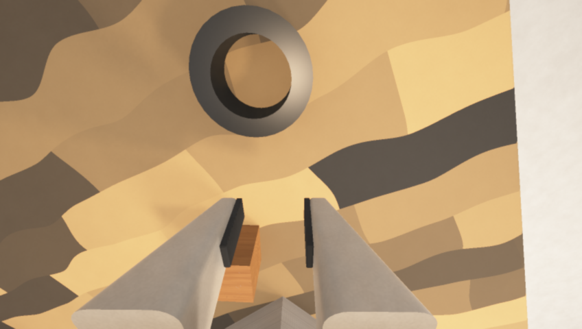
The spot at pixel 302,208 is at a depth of 14 cm.
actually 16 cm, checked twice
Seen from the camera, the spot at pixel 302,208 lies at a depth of 16 cm.
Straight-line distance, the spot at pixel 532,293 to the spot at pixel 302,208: 202 cm.
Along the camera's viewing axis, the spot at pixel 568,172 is 102 cm out.
